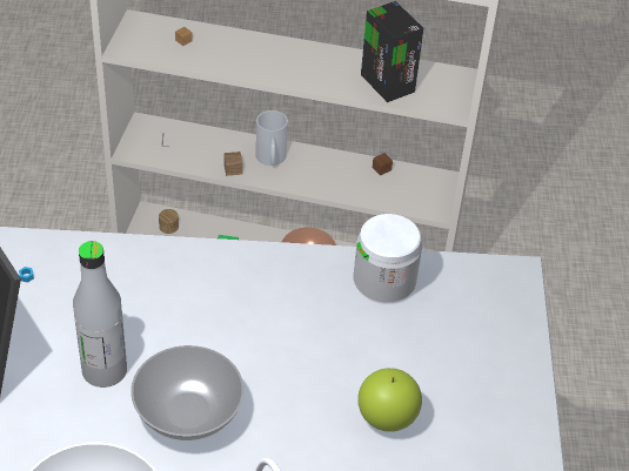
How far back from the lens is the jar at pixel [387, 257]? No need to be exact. 1.8m.
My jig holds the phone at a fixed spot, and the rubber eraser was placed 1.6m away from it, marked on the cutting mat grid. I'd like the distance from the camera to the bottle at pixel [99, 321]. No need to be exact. 1.6m.
